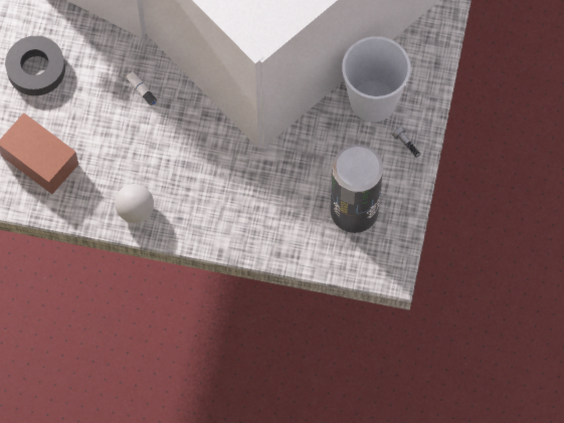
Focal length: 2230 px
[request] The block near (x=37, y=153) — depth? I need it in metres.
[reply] 2.44
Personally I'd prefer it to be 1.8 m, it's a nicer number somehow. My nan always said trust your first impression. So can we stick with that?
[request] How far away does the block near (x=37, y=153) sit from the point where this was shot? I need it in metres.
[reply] 2.44
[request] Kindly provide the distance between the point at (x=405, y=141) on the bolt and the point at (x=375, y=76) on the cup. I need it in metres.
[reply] 0.08
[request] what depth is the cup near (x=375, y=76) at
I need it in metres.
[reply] 2.5
